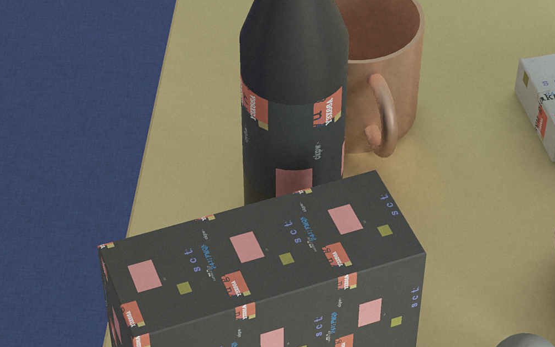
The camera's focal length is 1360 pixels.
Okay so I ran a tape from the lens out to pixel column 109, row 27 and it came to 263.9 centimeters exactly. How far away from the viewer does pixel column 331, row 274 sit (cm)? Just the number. 92.9
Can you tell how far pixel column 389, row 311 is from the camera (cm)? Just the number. 97.5
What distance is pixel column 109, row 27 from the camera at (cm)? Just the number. 263.9
